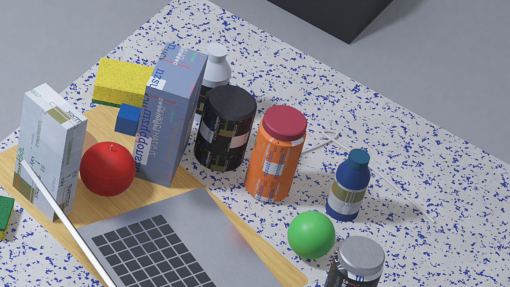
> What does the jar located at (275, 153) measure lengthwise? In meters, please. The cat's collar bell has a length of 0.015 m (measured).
approx. 0.15 m
